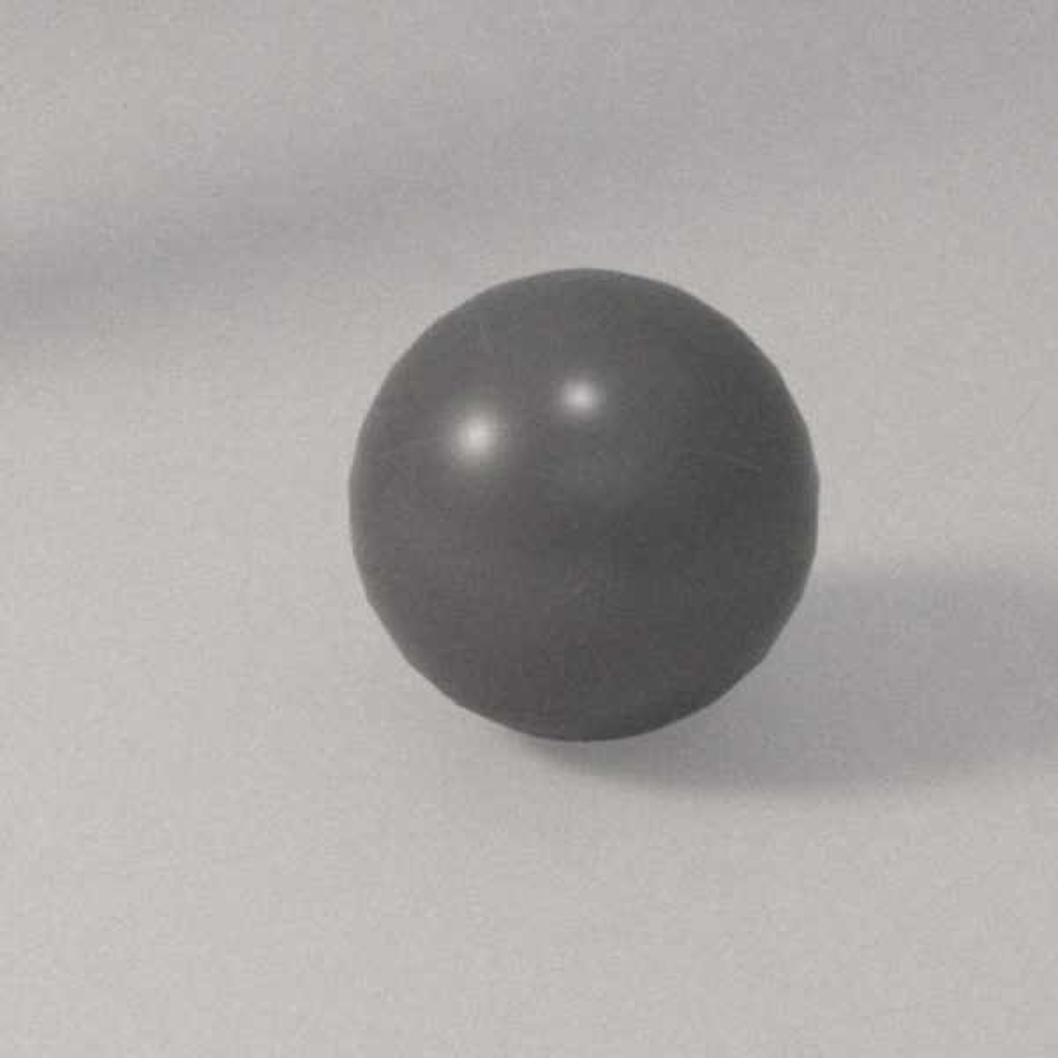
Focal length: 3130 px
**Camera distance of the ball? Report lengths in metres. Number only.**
0.41

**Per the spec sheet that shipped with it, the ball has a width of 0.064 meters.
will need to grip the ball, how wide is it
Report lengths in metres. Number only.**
0.064

